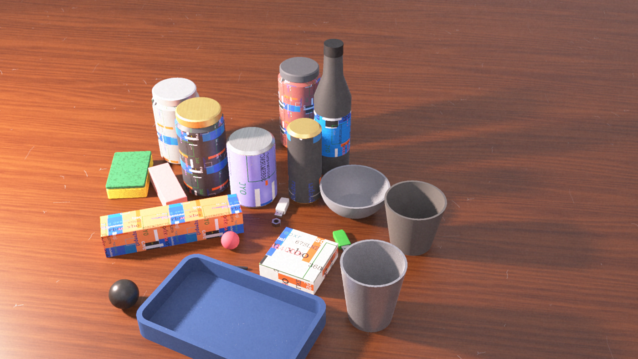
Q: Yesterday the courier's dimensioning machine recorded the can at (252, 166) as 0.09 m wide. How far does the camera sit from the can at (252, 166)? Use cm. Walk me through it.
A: Physical size = 9.0 cm (from the question)
Opposite edges: (229, 168), (275, 166)
Size in pixels = √((275 - 229)² + (168 - 166)²) = 46 px
Focal length ≈ 700 px
Distance from the camera = focal length × physical size / size in pixels = 700 × 9.0 / 46 = 137.0 cm
